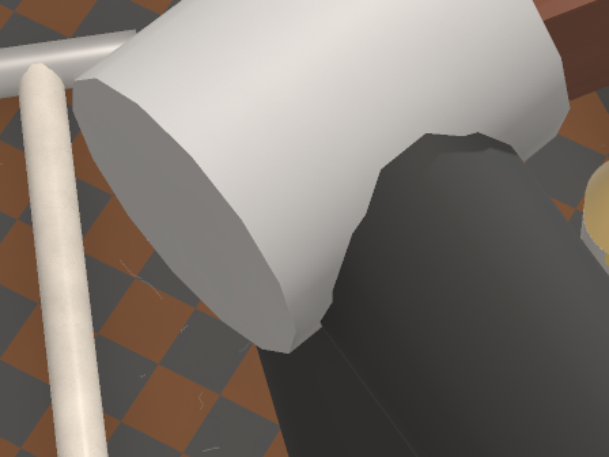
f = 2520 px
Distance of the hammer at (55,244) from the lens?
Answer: Roughly 131.6 centimeters.
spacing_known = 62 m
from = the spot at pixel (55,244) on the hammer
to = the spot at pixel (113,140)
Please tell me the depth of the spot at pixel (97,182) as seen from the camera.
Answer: Roughly 136.2 centimeters.
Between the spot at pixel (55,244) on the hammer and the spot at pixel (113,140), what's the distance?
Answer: I think there's been a mix-up: it looks like 61.6 centimeters, not 62 m.
